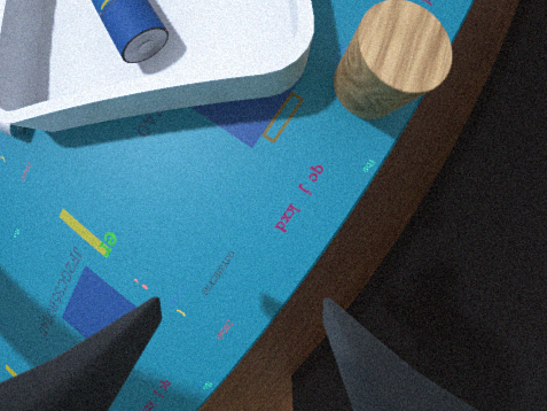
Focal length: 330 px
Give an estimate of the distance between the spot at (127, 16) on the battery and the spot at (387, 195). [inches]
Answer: 30.9
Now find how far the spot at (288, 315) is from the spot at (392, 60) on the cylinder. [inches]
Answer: 32.7
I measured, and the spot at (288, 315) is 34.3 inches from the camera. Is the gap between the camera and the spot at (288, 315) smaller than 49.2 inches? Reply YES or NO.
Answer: YES.
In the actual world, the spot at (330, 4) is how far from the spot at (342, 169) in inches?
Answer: 4.4
